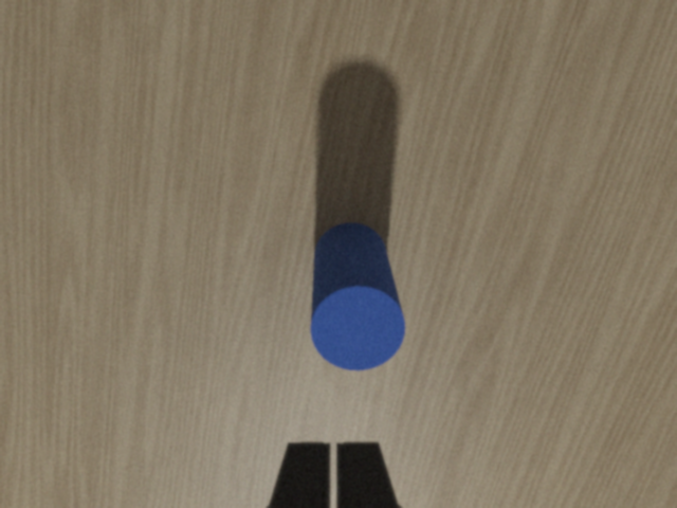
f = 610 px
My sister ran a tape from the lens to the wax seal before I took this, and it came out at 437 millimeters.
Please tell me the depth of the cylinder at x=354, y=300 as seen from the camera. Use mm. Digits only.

155

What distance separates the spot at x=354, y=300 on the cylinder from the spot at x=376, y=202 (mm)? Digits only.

53

